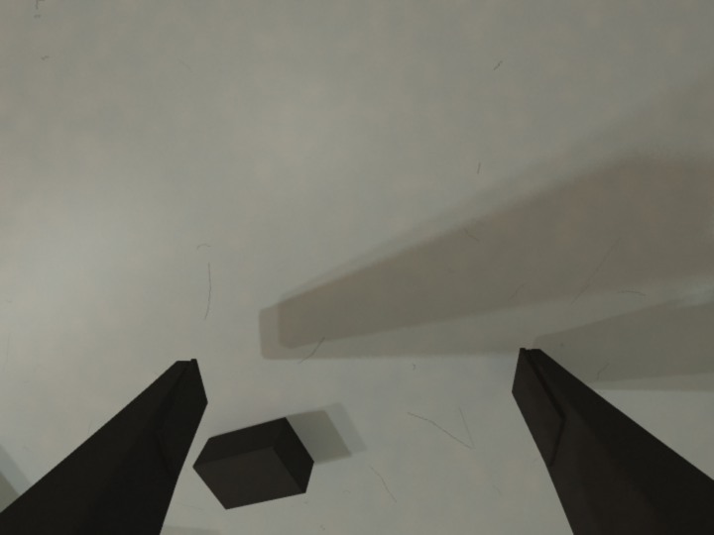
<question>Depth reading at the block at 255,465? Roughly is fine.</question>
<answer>5 inches.</answer>
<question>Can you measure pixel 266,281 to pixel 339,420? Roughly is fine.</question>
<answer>2 inches.</answer>
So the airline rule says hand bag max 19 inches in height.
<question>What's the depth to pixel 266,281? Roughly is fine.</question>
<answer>5 inches.</answer>
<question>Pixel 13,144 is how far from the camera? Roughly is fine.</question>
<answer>5 inches.</answer>
